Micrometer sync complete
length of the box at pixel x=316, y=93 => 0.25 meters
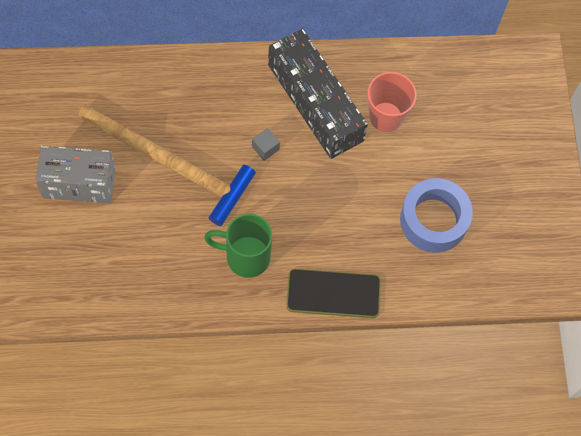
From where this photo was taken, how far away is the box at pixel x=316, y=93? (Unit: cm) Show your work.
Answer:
Real span = 25.0 cm (your figure)
Opposite edges: (280, 39), (352, 146)
Span in the image = sqrt((352 - 280)^2 + (146 - 39)^2) = 129 px
Focal length ≈ 1220 px
Depth = focal length * real span / span in the image = 1220 * 25.0 / 129 = 236.4 cm
